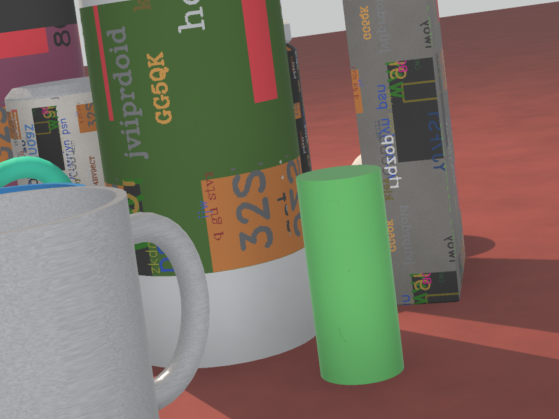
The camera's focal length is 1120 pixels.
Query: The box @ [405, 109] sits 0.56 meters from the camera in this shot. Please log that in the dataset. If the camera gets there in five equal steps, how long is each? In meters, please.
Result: 0.112 meters
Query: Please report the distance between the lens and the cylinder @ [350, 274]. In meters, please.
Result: 0.46 meters
